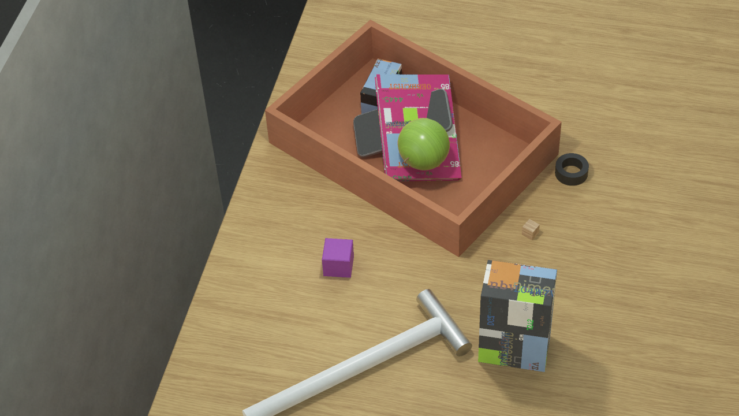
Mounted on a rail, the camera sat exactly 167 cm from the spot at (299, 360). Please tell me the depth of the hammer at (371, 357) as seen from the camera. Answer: 165 cm
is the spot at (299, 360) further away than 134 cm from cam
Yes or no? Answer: Yes
